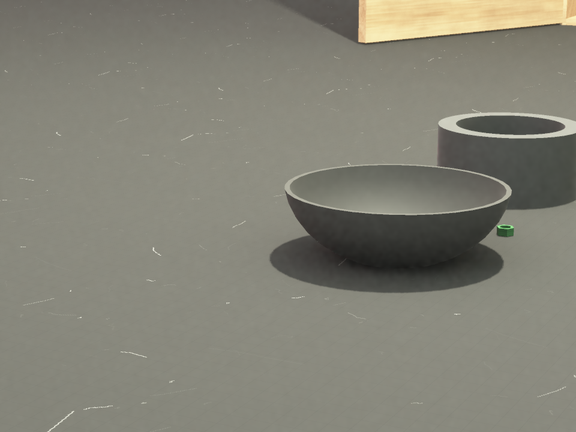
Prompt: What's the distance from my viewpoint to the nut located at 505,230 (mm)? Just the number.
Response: 860

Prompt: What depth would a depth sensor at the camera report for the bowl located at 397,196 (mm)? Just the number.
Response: 869

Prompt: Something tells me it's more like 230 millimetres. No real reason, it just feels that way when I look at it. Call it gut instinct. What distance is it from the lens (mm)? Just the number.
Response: 869

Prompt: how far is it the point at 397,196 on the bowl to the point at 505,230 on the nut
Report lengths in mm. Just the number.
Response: 70

